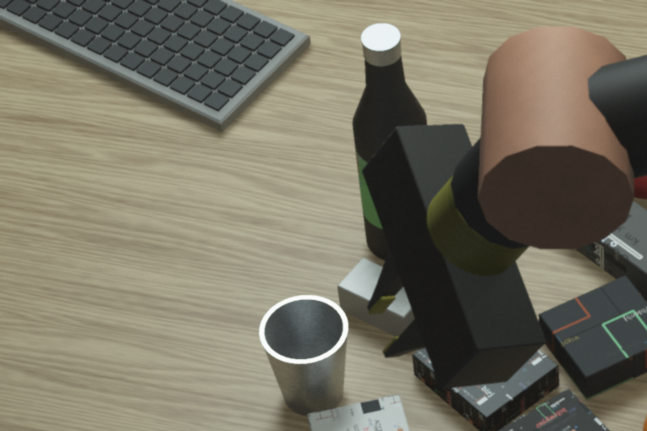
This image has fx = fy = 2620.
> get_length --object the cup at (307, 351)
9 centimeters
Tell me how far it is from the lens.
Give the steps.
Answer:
Actual size = 9.0 cm, as given
Endpoints: (294, 298), (327, 408)
Size in pixels = √((327 − 294)² + (408 − 298)²) = 115 px
Depth = focal length × actual size ÷ size in pixels = 2620 × 9.0 ÷ 115 = 205.0 cm
